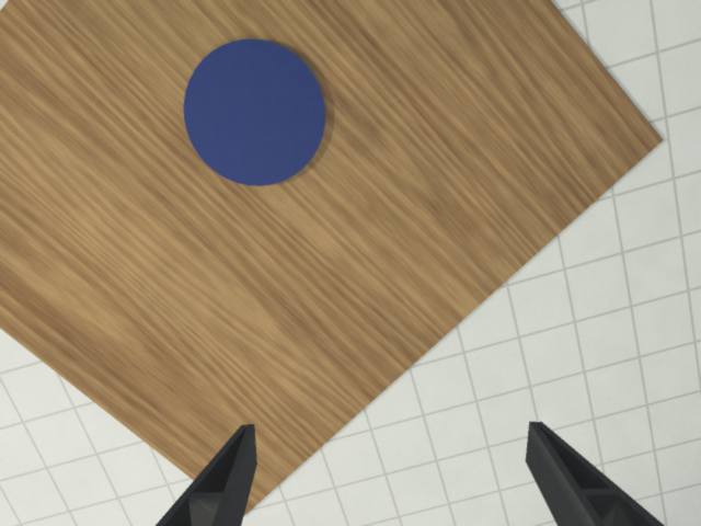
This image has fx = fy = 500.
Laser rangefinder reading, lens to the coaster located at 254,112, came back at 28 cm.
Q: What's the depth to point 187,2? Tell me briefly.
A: Measured from the camera, point 187,2 is 26.9 cm away.
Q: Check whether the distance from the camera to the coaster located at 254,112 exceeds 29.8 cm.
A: no
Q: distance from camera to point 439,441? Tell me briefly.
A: The camera sees point 439,441 at a depth of 34.1 cm.
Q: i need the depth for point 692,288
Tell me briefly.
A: Point 692,288 sits 31.6 cm from the camera.
